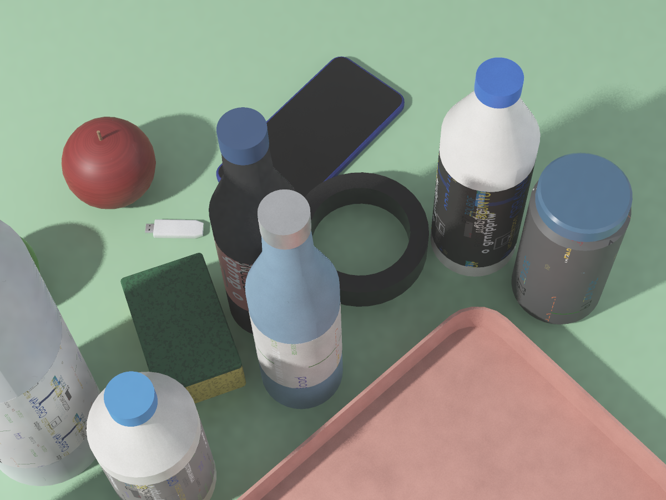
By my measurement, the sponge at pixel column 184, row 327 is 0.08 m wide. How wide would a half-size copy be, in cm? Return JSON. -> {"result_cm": 4}
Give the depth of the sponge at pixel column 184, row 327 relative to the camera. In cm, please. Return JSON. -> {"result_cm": 110.4}
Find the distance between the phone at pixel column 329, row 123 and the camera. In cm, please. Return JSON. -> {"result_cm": 125.7}
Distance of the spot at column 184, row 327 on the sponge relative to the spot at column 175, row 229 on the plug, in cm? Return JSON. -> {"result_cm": 13.7}
